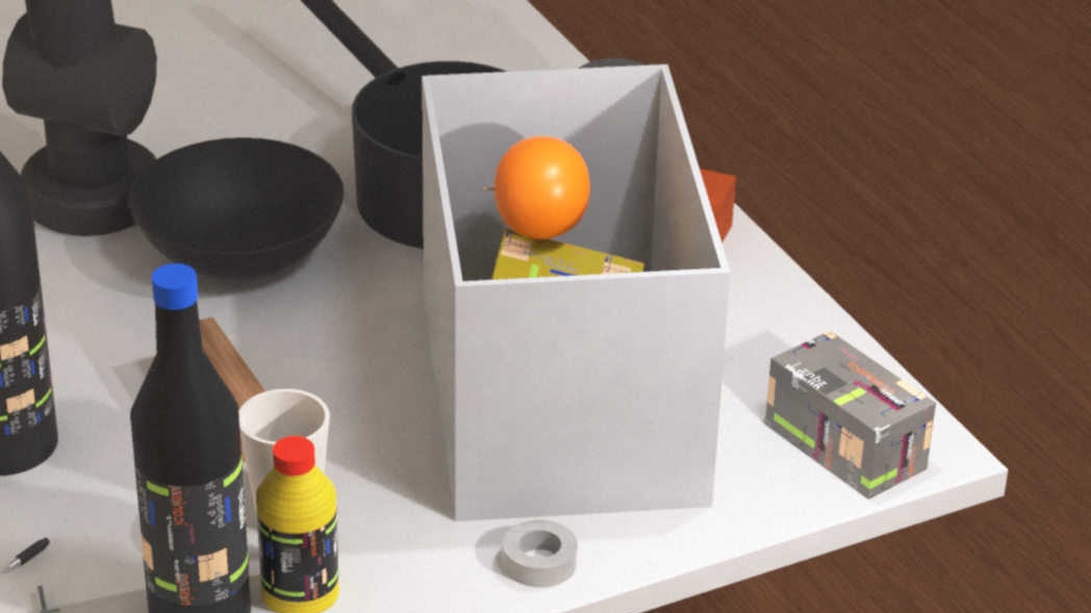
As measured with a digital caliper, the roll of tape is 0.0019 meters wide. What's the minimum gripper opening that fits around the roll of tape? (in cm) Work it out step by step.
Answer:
0.0019 meters can't be right, so I'll go by the picture.
Distance: about 201.7 cm
Edge pixels: (502, 553), (577, 553)
Size in the image = 577 - 502 = 75 px
Focal length: about 2700 px
True size = distance * size in the image / focal length = 201.7 * 75 / 2700 = 5.6 cm
